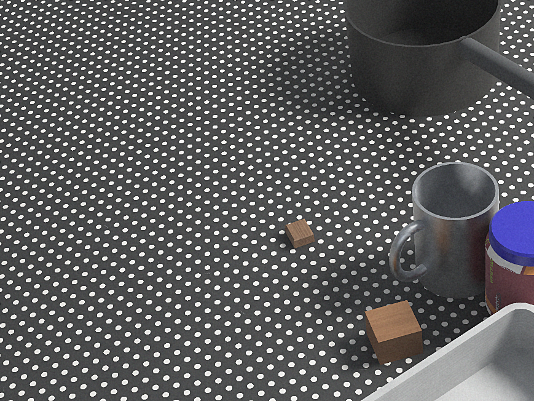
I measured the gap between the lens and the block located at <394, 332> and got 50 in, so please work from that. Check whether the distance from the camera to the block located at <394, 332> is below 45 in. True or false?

false

